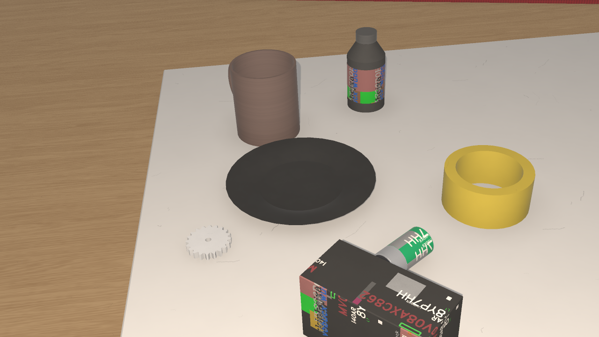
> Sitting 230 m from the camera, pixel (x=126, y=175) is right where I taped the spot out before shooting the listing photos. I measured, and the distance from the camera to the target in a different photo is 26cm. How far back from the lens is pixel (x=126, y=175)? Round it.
230 m can't be right. It looks like about 232cm.
